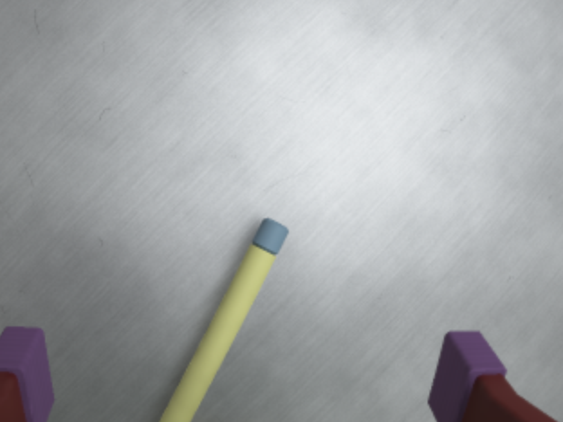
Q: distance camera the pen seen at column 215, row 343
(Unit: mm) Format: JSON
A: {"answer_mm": 186}
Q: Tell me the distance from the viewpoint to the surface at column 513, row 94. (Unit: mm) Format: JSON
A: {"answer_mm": 220}
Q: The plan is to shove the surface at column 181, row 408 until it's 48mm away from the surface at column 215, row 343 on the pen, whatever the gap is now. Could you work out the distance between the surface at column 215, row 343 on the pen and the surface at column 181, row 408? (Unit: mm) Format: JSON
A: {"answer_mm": 26}
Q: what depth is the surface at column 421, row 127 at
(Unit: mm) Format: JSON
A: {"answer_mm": 211}
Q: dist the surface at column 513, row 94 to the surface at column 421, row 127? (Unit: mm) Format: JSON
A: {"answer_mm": 47}
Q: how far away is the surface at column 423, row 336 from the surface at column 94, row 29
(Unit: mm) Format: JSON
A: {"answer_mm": 165}
